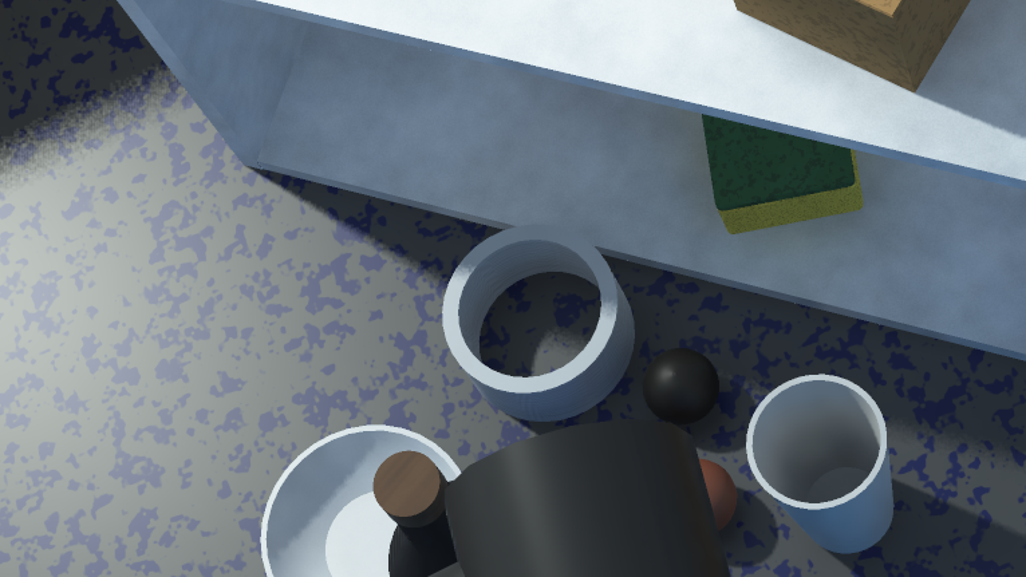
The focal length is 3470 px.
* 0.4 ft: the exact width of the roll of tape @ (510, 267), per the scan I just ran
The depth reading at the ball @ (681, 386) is 7.8 ft.
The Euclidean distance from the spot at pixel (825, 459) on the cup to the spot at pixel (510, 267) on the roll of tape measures 0.9 ft.
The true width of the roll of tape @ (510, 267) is 0.4 ft.
